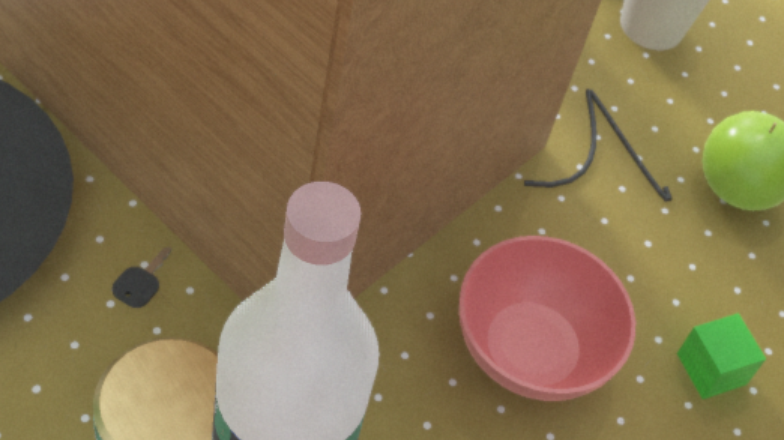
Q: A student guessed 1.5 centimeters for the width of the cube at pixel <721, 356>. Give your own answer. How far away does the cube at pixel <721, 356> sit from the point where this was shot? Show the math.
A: True size ≈ 5.0 cm
Edge pixels: (688, 373), (753, 337)
Size in the image = √((753 - 688)² + (373 - 337)²) = 74 px
Focal length ≈ 1240 px
Distance = focal length × true size / size in the image = 1240 × 5.0 / 74 = 83.8 cm
